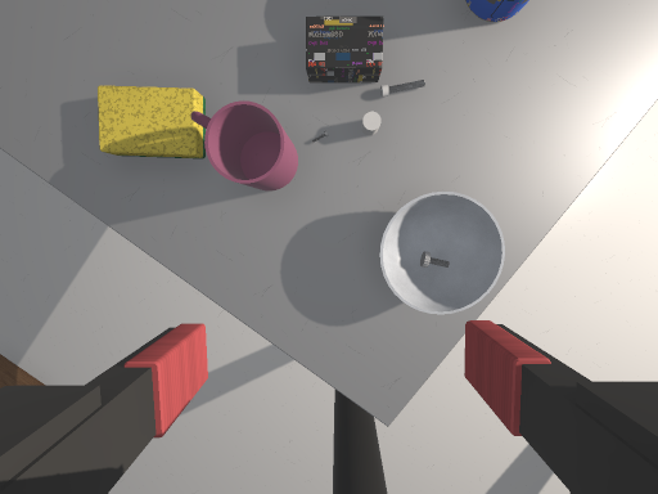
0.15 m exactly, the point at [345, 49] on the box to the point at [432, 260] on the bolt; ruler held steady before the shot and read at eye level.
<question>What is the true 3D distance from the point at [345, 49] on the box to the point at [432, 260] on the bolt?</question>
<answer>As the crow flies, the point at [345, 49] on the box to the point at [432, 260] on the bolt is 0.15 m.</answer>
